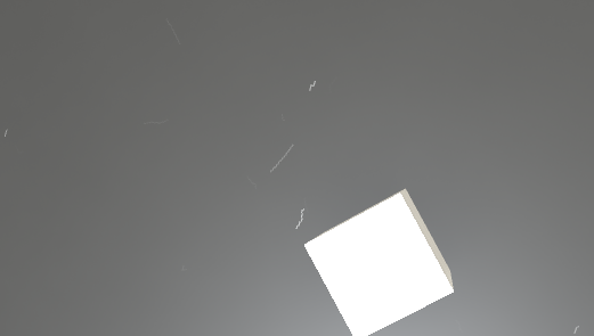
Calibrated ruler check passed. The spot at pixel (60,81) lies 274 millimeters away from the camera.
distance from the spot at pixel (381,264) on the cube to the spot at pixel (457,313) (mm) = 58
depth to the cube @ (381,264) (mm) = 198
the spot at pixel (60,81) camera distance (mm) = 274
